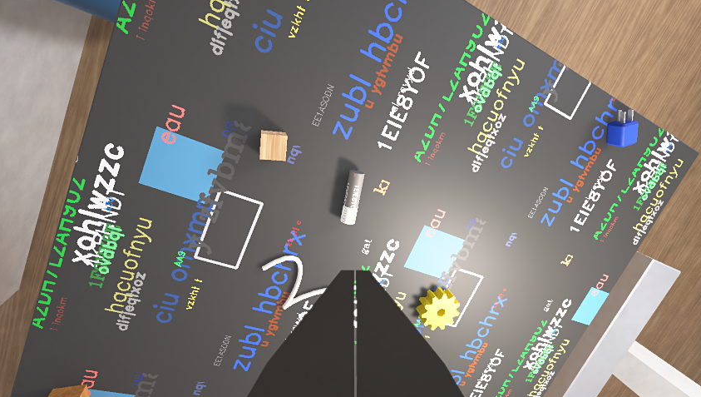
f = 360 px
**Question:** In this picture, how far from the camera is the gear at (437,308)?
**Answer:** 0.523m.

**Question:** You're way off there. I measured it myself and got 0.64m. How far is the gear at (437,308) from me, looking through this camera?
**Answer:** 0.64m.

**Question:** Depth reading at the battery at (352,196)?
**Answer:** 0.539m.

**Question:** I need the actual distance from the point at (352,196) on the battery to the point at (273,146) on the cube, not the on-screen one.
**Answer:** 0.137m.

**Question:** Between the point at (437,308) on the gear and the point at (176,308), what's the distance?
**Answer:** 0.426m.

